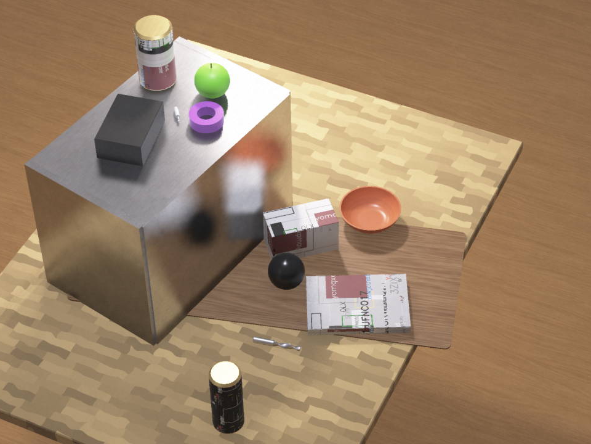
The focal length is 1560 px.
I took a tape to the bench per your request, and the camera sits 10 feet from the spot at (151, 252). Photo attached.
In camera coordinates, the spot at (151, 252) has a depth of 10 feet.
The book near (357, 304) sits 11 feet from the camera.
